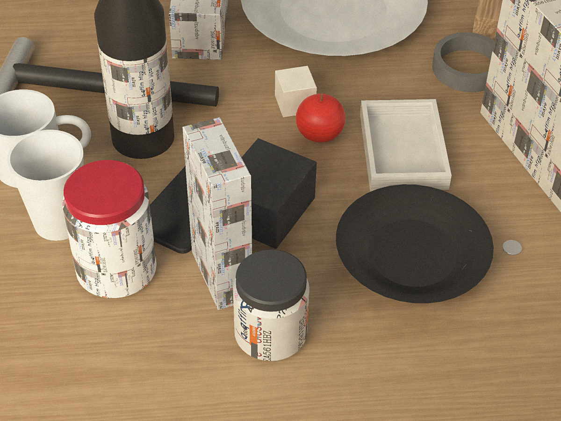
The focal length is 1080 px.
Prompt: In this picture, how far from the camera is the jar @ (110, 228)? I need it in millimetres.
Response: 1063 millimetres

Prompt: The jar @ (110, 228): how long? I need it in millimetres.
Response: 148 millimetres

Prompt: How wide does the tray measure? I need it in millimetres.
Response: 96 millimetres

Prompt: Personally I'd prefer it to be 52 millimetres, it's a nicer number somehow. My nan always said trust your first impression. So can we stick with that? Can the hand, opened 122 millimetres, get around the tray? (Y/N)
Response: Y

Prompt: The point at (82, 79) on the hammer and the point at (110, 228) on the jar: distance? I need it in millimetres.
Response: 351 millimetres

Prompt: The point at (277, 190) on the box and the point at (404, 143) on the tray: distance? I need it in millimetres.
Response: 212 millimetres

